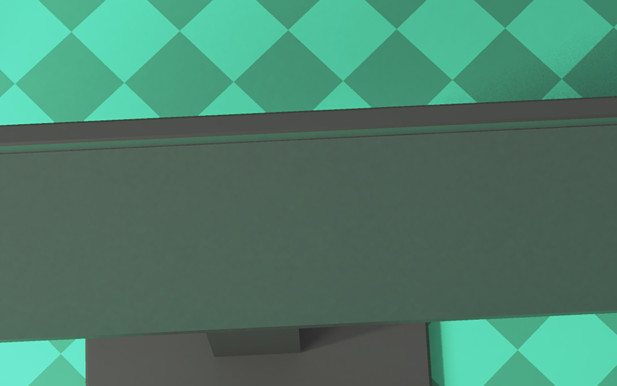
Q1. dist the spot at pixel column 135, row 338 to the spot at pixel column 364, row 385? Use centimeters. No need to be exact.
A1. about 15cm

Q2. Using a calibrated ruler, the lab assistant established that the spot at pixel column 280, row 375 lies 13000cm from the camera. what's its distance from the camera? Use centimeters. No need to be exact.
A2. Roughly 109cm. The 13000cm figure must have the wrong number or unit.

